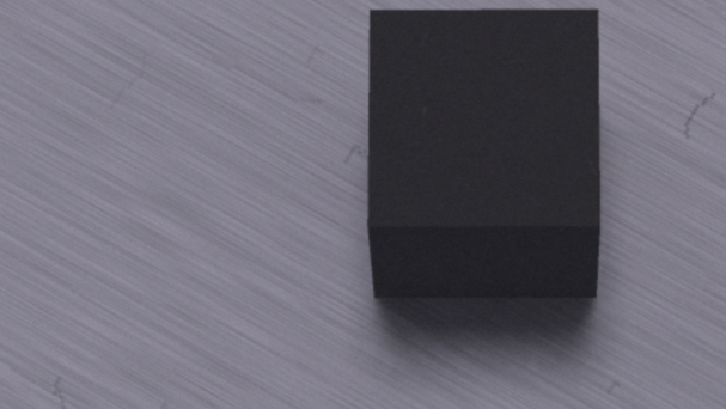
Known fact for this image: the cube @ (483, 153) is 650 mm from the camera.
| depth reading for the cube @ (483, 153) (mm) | 650 |
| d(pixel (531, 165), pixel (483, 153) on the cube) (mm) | 7 |
